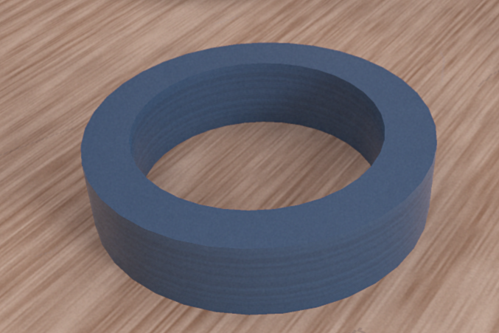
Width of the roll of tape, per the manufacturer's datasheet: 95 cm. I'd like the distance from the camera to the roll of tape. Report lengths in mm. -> Around 191 mm.
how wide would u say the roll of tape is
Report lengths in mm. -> Roughly 95 mm. The 95 cm figure must have the wrong number or unit.
